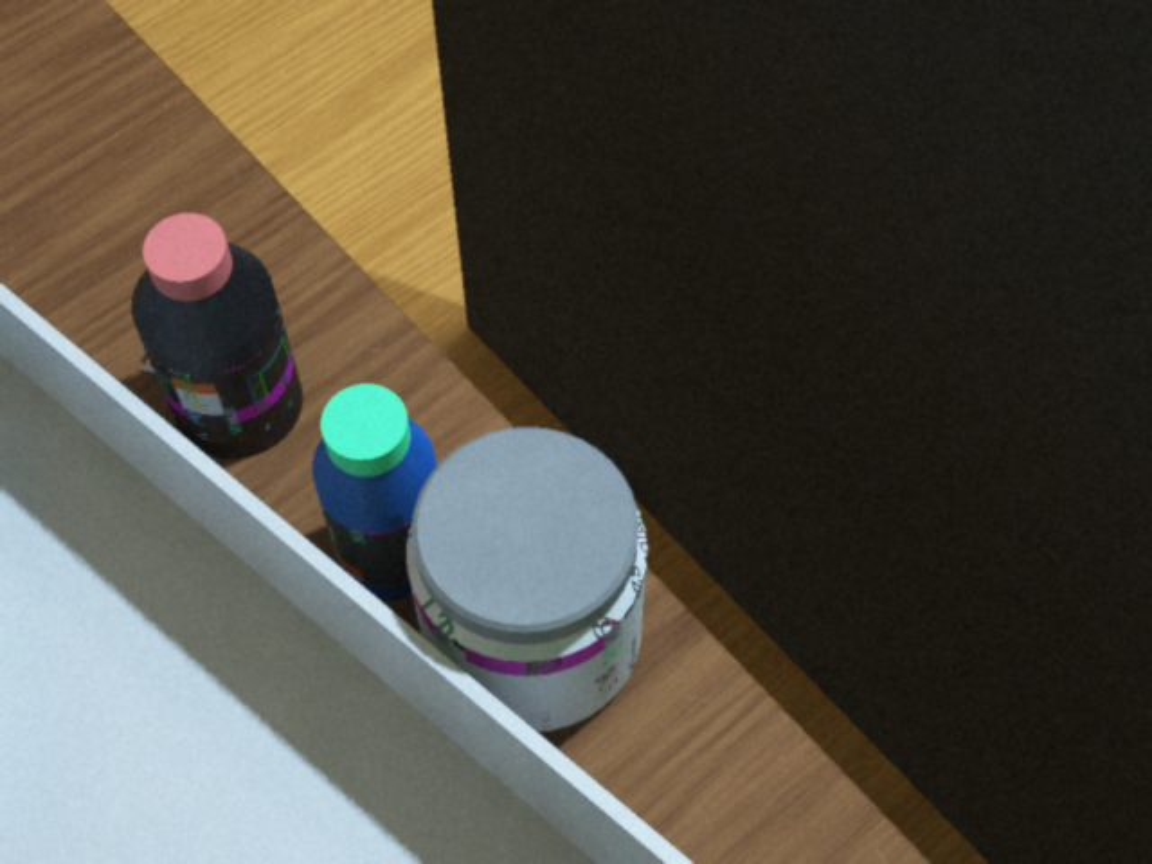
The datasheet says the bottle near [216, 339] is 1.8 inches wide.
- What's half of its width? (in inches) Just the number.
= 0.9
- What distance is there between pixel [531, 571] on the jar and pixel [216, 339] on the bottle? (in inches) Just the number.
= 5.3
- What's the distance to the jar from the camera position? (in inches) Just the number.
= 20.3
